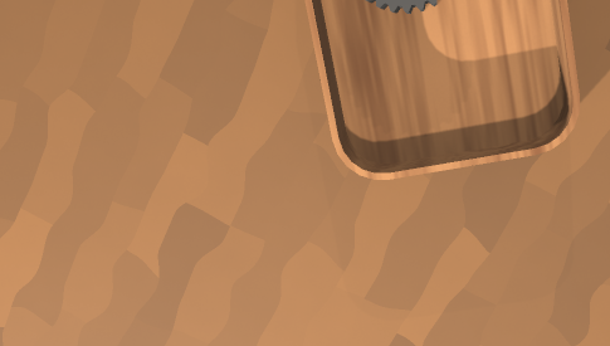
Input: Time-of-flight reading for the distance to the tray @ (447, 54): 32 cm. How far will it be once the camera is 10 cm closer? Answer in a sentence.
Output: That would be 22 cm.
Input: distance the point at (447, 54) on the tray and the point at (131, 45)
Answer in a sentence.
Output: It comes to 14 cm.
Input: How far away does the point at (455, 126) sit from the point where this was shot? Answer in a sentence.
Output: The depth is 32 cm.
